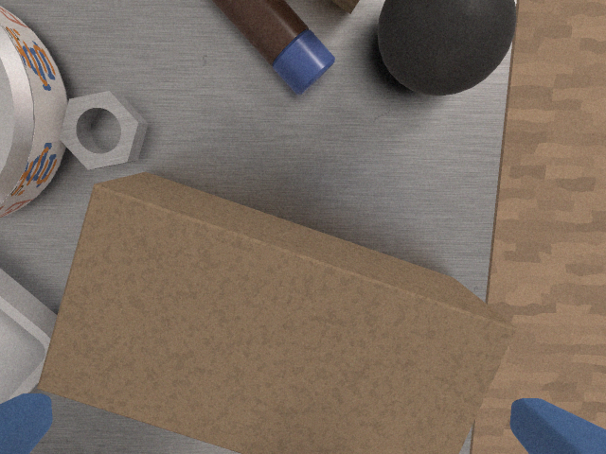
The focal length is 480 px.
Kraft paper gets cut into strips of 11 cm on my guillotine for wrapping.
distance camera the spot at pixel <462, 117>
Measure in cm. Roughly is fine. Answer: 19 cm
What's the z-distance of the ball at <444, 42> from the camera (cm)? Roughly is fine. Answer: 14 cm
